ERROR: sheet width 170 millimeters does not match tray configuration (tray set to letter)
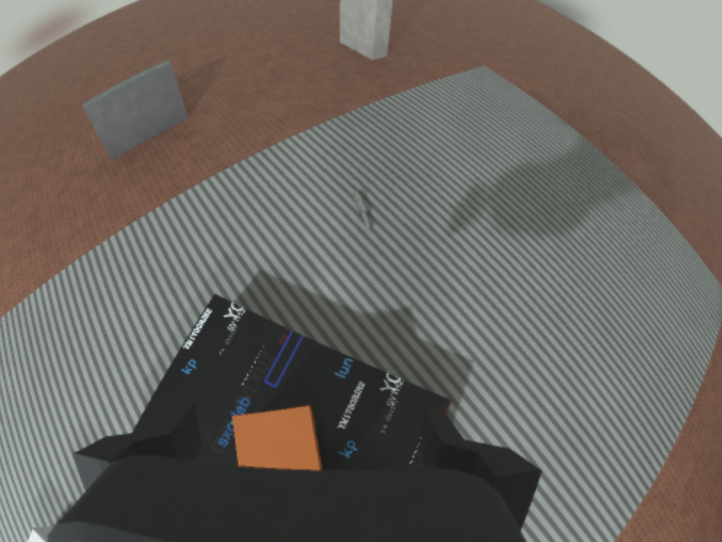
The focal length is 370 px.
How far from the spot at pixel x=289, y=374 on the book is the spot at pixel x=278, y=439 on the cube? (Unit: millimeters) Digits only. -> 70
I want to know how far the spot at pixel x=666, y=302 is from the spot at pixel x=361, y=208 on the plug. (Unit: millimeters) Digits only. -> 402
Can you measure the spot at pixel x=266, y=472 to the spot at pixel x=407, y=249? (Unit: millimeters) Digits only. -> 313
